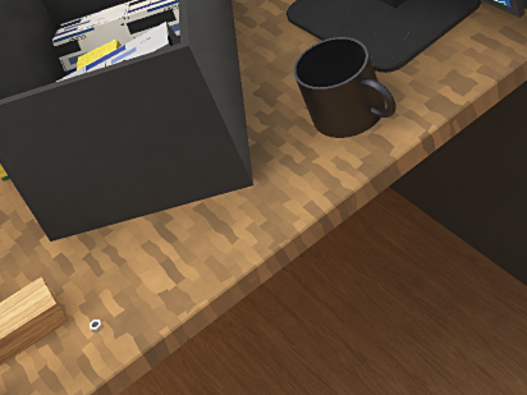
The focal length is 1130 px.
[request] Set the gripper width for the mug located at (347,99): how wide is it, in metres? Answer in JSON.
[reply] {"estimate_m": 0.09}
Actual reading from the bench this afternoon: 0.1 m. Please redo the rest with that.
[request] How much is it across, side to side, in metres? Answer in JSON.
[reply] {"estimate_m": 0.1}
